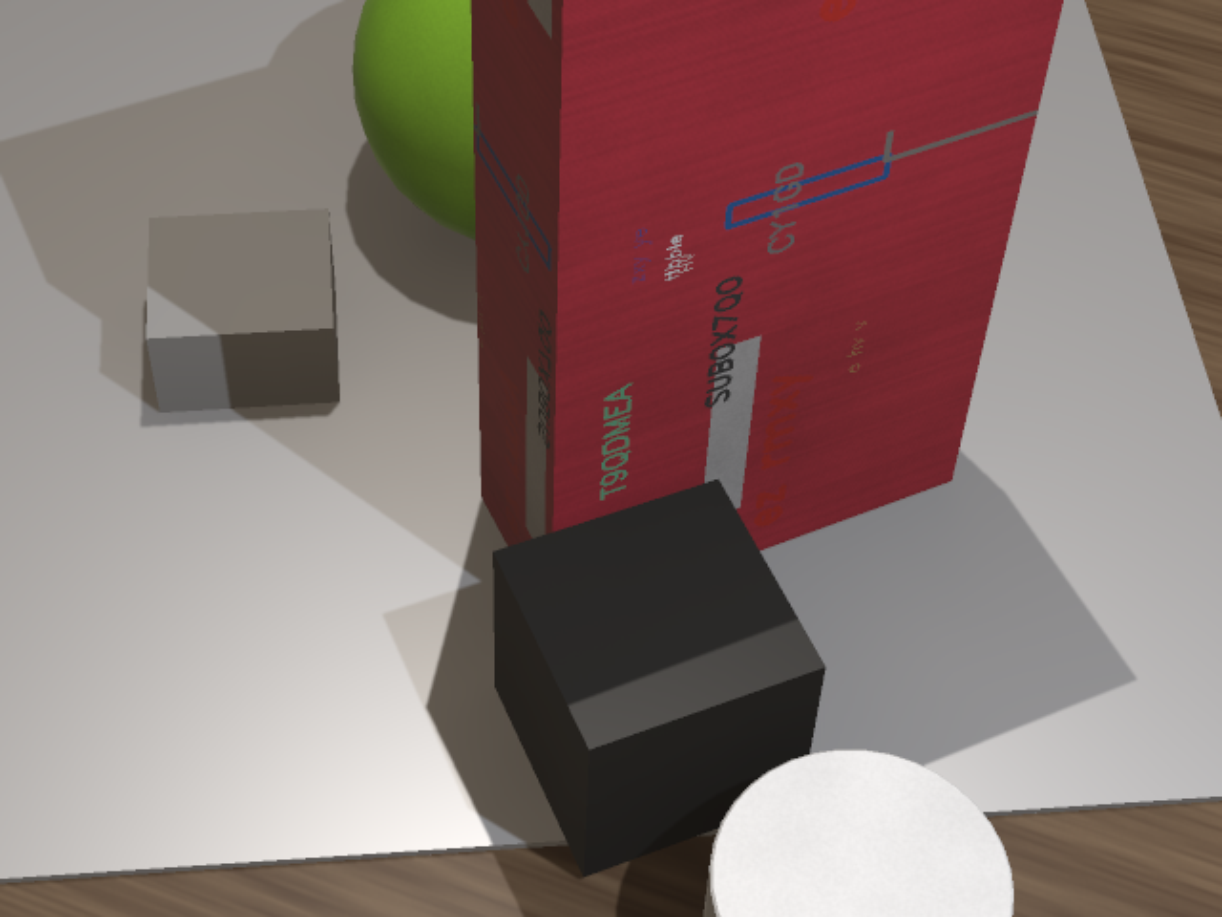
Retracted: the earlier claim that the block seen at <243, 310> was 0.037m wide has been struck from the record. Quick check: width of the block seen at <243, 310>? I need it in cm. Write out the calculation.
Distance ~ 46.5 cm
Edge pixels: (148, 315), (335, 305)
Size in pixels = sqrt((335 - 148)**2 + (315 - 305)**2) = 187 px
Focal length ~ 2370 px
Real size = distance * size in pixels / focal length = 46.5 * 187 / 2370 = 3.7 cm
